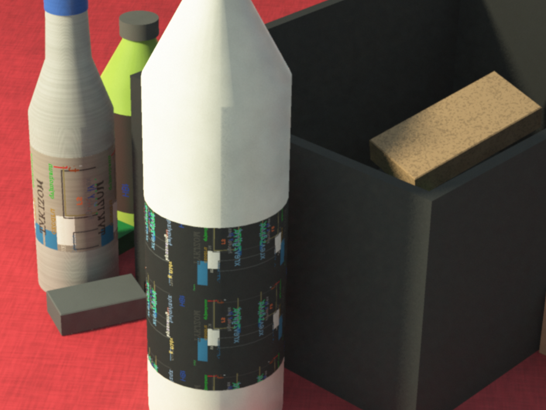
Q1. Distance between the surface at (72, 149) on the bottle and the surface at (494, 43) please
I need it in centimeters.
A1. Roughly 41.7 centimetres.

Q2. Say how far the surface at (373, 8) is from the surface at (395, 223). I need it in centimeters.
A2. About 34 centimetres.

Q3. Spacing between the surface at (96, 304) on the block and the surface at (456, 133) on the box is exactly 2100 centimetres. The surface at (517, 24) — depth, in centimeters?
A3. I'd say 127 centimetres.

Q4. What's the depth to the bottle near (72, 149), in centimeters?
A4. 105.1 centimetres, roughly.

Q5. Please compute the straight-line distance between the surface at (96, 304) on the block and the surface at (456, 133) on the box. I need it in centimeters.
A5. That 2100 centimetres doesn't fit this picture. I'd estimate 31.7 centimetres.

